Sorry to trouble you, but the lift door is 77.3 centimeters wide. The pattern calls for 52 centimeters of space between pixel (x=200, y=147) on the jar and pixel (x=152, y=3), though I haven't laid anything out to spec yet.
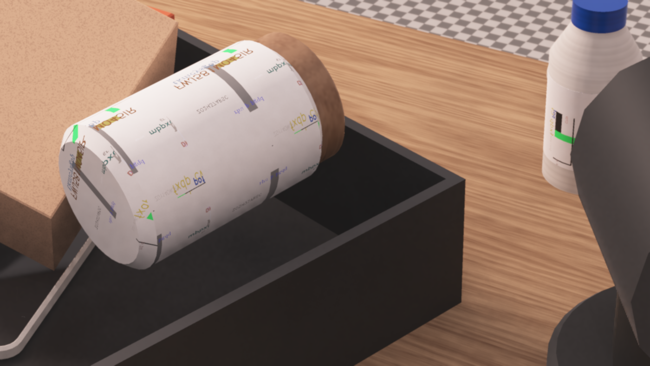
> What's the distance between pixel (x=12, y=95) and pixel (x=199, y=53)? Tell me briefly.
I get 14.6 centimeters.
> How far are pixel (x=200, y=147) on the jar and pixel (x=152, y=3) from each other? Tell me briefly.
41.5 centimeters
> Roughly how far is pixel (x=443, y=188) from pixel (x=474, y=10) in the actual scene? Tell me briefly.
About 183.4 centimeters apart.
